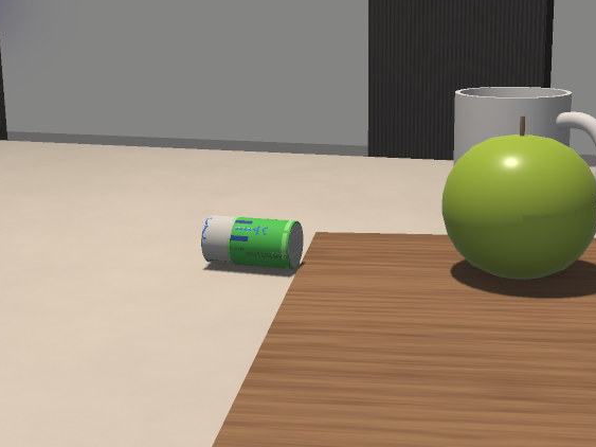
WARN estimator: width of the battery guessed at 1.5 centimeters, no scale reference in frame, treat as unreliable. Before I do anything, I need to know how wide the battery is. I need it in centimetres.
2.5 centimeters
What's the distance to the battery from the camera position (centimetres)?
48.9 centimeters
